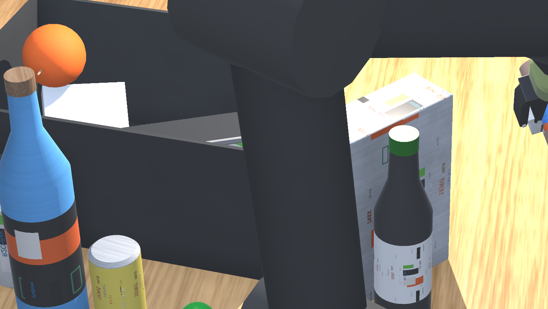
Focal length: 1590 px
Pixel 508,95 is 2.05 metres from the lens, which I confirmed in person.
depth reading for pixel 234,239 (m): 1.73
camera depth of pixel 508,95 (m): 2.05
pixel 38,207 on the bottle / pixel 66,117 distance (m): 0.31
